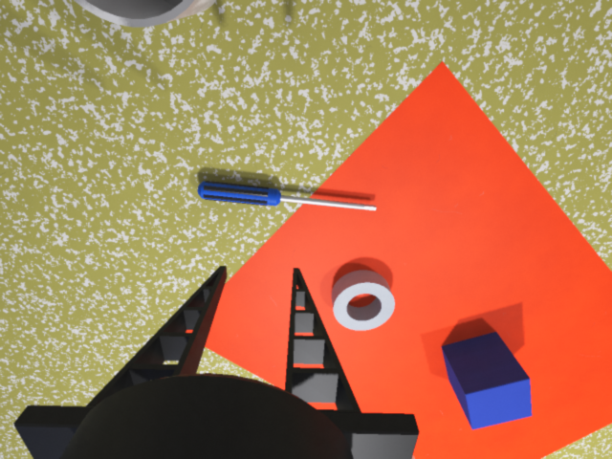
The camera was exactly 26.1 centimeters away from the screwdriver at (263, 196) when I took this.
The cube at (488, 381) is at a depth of 31.5 centimeters.
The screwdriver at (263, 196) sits 26.1 centimeters from the camera.
